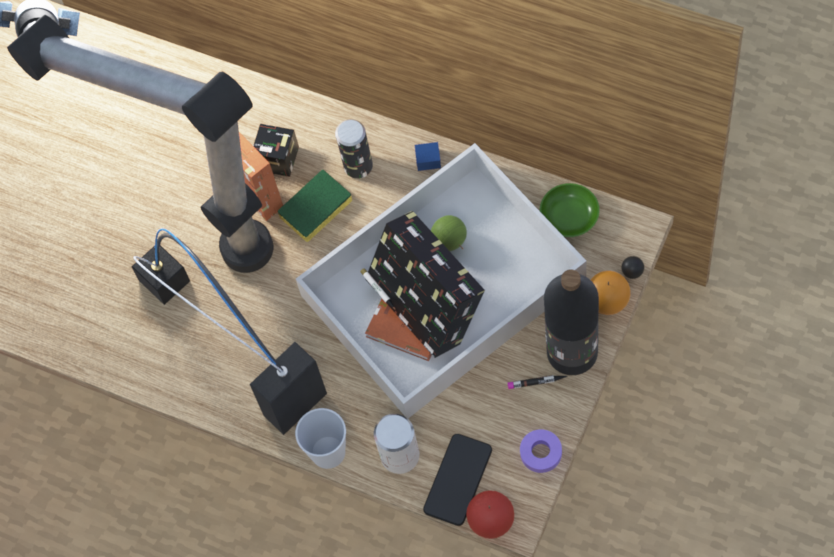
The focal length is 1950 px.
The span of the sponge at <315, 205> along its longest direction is 0.12 m.
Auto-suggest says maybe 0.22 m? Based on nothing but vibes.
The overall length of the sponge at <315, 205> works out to 0.12 m.
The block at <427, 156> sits 3.48 m from the camera.
